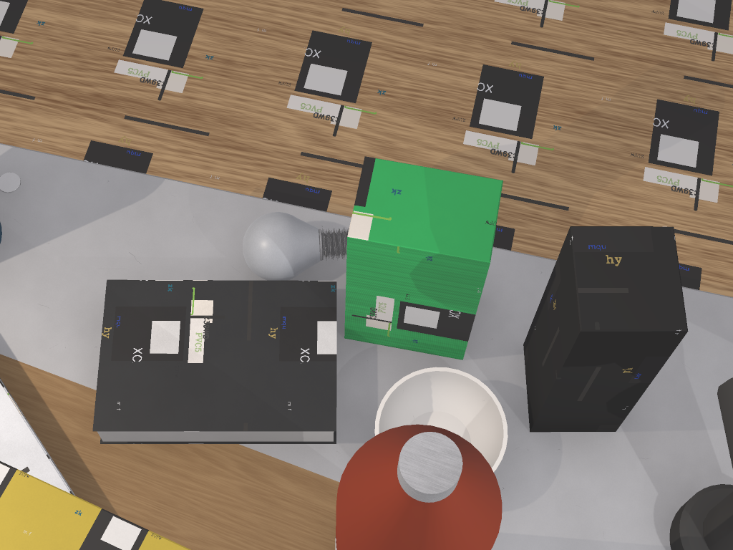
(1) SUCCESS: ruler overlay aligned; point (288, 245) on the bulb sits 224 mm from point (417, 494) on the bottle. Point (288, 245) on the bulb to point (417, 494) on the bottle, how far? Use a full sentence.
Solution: From point (288, 245) on the bulb to point (417, 494) on the bottle it is 224 mm.
